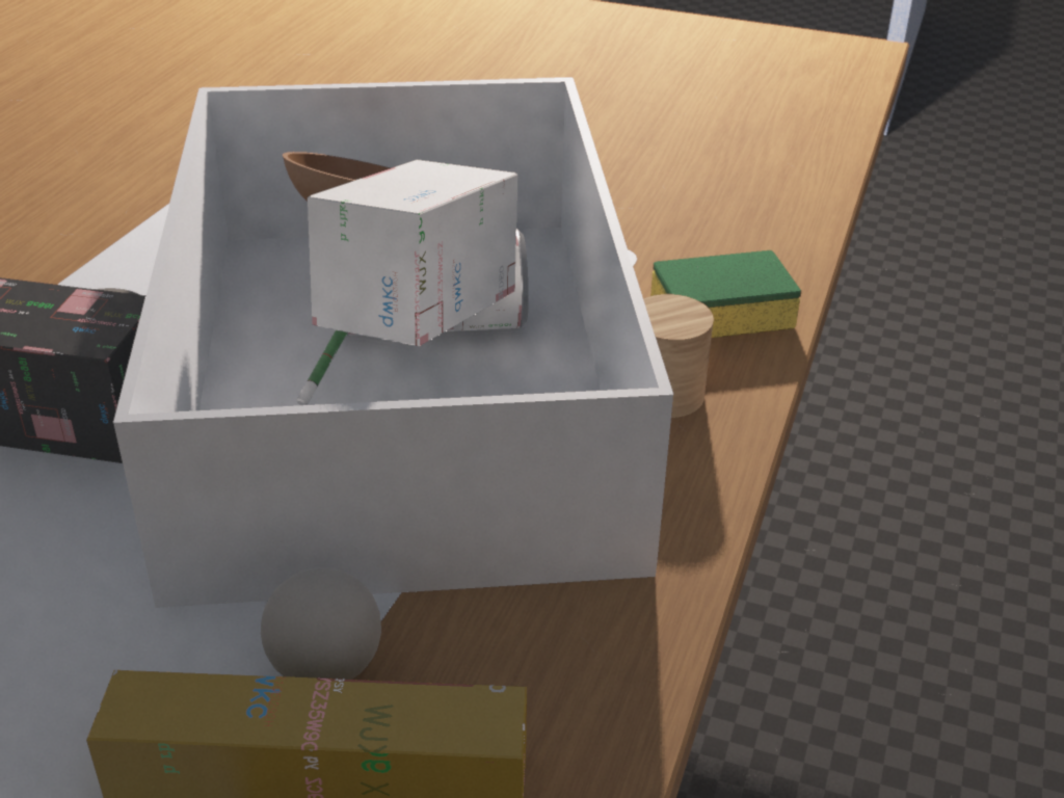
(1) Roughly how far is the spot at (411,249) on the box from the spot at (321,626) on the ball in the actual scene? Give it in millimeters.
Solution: 206 mm
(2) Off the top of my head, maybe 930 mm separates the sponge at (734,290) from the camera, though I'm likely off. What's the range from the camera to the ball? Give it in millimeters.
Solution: 590 mm
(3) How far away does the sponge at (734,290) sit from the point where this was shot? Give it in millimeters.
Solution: 863 mm
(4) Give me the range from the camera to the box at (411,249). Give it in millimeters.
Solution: 681 mm
